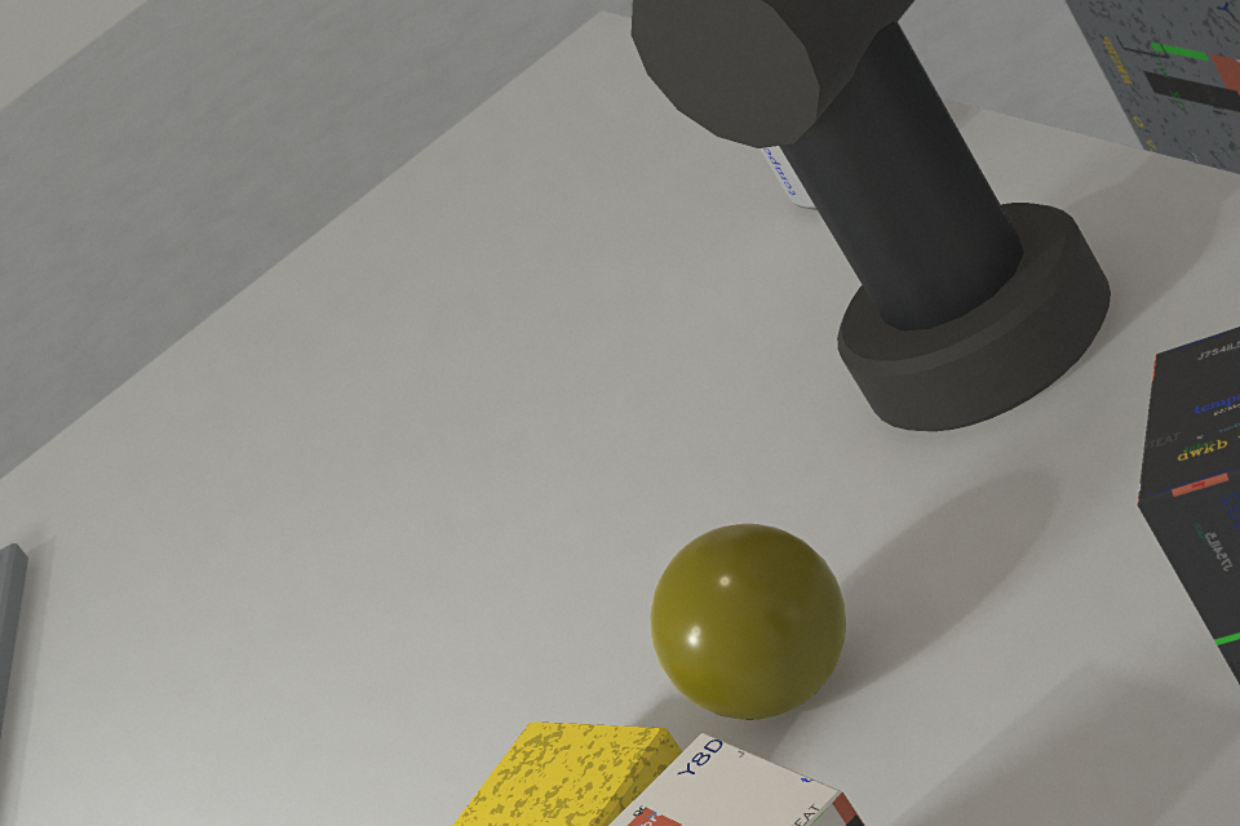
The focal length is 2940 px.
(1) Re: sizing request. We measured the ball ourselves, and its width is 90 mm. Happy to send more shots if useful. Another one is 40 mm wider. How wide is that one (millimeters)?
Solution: 130 mm
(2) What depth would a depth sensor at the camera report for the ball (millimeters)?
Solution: 1326 mm
